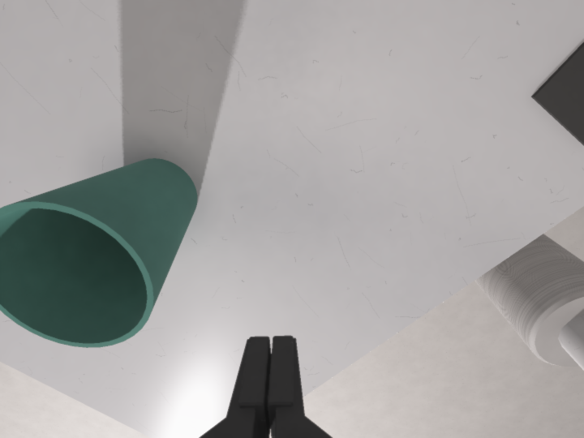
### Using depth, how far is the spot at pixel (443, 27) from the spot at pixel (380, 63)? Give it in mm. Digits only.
41

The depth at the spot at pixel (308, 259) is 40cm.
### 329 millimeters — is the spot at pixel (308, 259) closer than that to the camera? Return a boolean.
False

